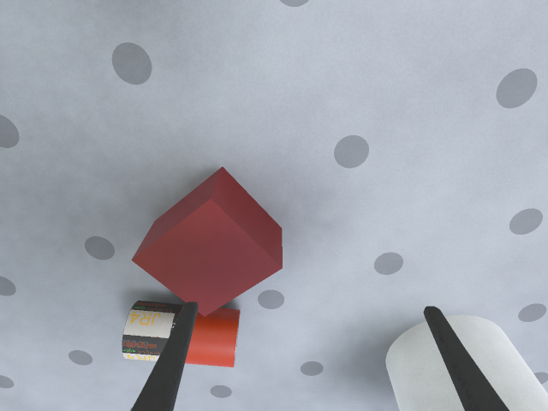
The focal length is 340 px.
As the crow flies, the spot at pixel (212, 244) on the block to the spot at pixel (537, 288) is 157 millimeters.
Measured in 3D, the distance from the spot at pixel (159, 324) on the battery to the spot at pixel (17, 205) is 78 millimeters.
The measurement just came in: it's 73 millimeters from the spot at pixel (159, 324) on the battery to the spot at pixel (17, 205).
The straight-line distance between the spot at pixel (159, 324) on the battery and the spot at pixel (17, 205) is 73 millimeters.
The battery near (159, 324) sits 139 millimeters from the camera.
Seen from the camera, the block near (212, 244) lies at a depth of 110 millimeters.
